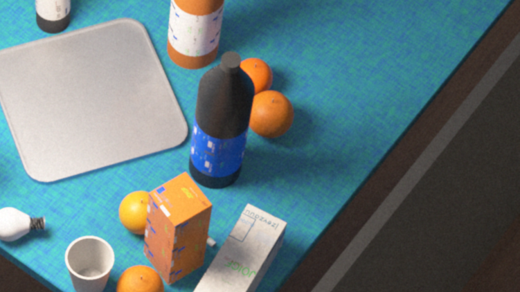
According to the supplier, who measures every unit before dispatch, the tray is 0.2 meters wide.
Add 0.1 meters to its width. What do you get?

0.3 meters

